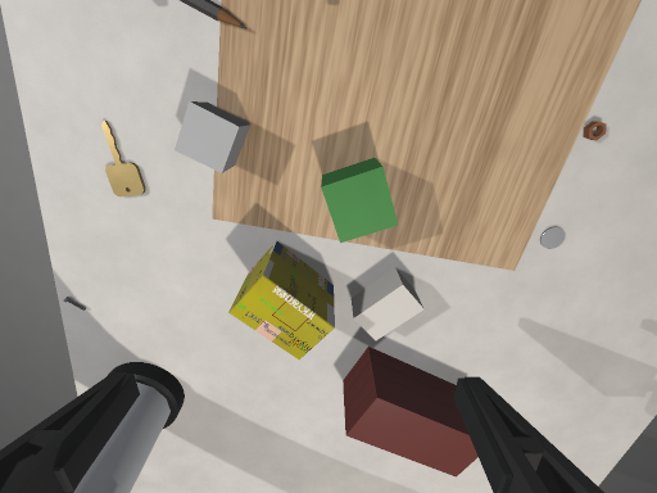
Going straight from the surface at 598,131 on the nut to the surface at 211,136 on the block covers 0.303 metres.
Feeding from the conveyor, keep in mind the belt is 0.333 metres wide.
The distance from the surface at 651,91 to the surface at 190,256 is 0.407 metres.
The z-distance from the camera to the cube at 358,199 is 0.232 metres.
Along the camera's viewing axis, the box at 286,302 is 0.242 metres out.
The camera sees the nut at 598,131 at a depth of 0.255 metres.
